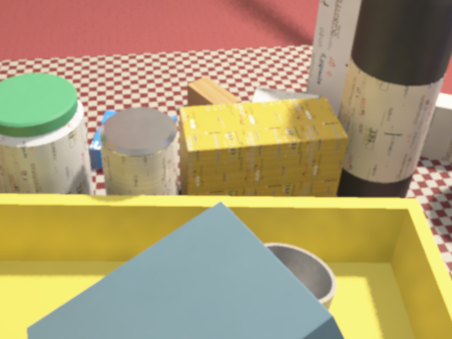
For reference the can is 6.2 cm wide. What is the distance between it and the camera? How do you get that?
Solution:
Physical size = 6.2 cm (as stated)
Edge pixels: (101, 151), (176, 151)
Apparent size = 176 − 101 = 75 px
Focal length ≈ 570 px
Distance from the camera = focal length × physical size / apparent size = 570 × 6.2 / 75 = 47.1 cm
